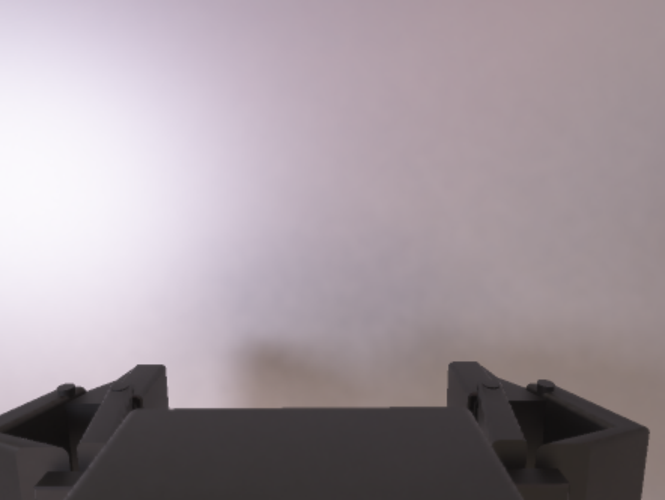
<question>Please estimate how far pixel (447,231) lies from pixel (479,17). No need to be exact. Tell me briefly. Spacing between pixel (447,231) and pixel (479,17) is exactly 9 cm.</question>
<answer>That's given as 9 cm.</answer>
